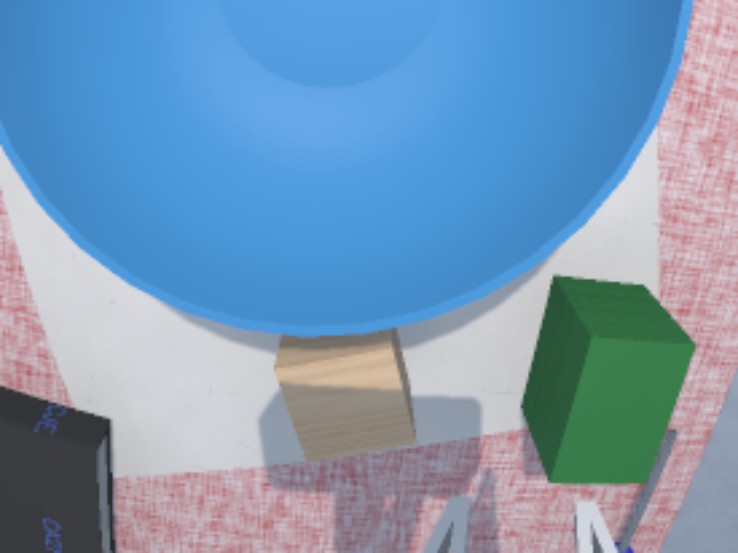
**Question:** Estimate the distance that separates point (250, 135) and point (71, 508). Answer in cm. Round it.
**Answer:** It comes to 17 centimetres.

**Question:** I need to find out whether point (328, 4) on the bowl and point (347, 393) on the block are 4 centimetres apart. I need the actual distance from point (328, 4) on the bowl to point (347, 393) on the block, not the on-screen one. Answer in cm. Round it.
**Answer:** About 12 centimetres, straight-line.

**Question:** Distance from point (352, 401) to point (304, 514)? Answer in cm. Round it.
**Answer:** 9 centimetres or so.

